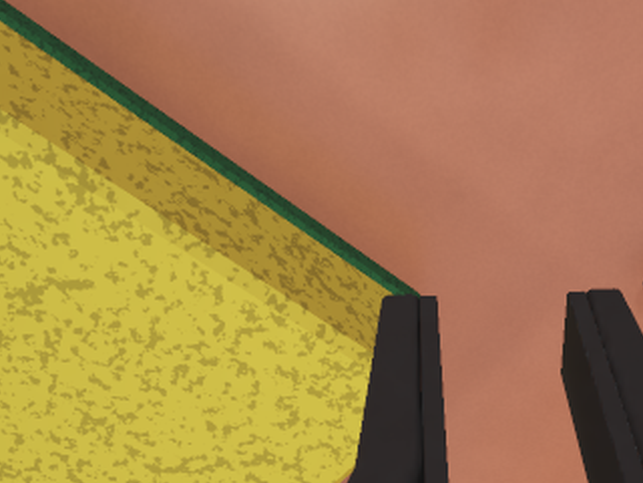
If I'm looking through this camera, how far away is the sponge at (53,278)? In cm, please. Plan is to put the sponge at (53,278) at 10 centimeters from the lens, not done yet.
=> 13.8
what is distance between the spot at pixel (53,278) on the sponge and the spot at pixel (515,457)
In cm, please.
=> 11.1
